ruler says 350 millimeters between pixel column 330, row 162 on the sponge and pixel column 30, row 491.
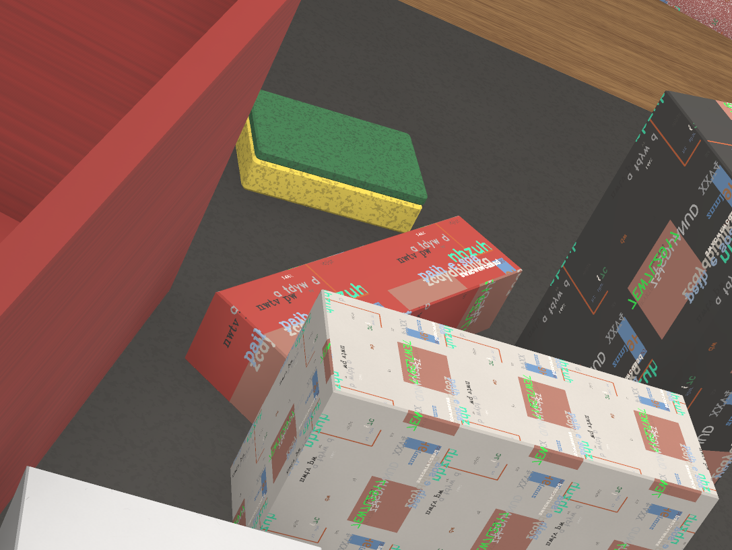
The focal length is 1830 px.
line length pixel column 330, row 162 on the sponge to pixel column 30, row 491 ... 350 millimeters.
